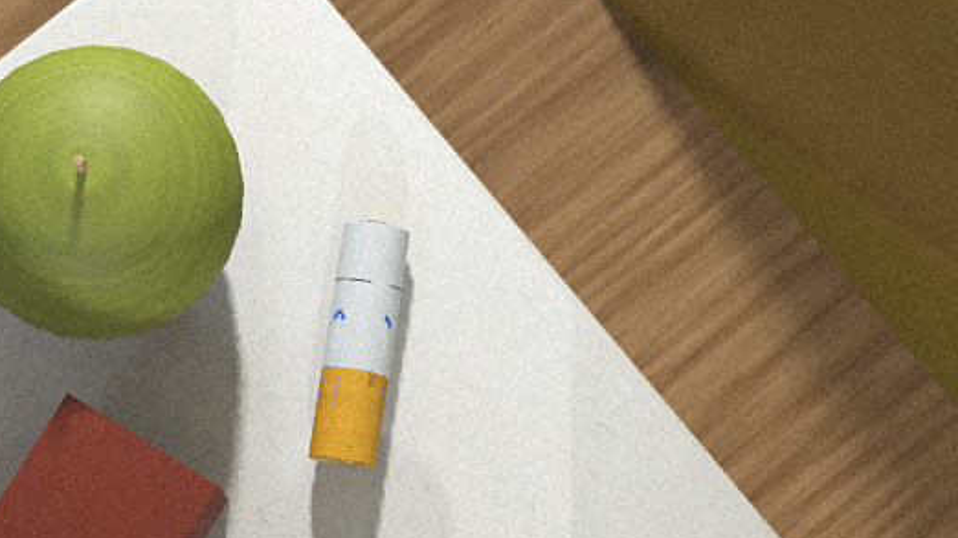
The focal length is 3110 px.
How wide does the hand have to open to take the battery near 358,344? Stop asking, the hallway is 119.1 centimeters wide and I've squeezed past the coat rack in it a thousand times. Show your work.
Depth: about 83.5 cm
Edges: (327, 338), (391, 347)
Size in the image = sqrt((391 - 327)^2 + (347 - 338)^2) = 65 px
Actual size = depth * size in the image / focal length = 83.5 * 65 / 3110 = 1.7 cm
